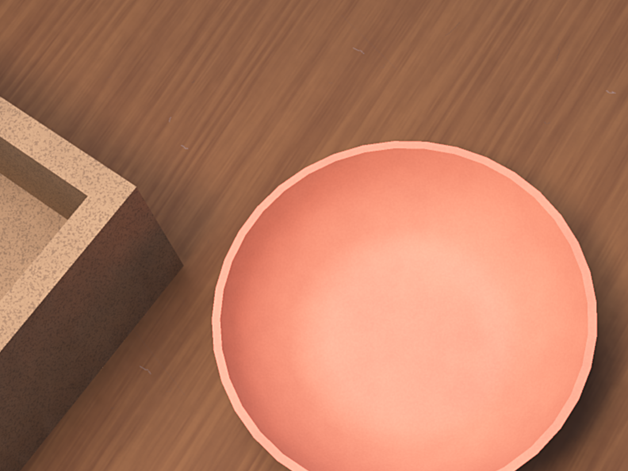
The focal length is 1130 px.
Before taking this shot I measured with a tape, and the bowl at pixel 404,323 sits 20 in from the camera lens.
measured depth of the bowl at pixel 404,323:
20 in
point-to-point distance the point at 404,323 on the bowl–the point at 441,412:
2 in
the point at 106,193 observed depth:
18 in
